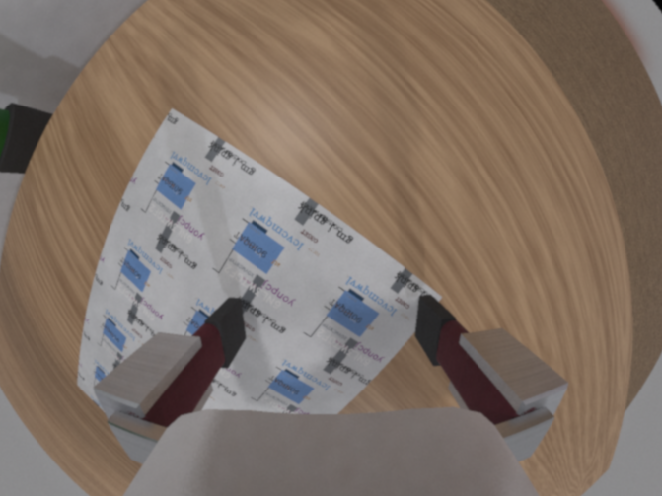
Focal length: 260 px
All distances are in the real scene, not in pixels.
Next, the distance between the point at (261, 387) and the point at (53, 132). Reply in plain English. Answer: Straight line: 0.299 metres.
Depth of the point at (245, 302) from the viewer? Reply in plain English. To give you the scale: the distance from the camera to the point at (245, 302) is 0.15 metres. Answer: I'll go with the given 0.15 metres.
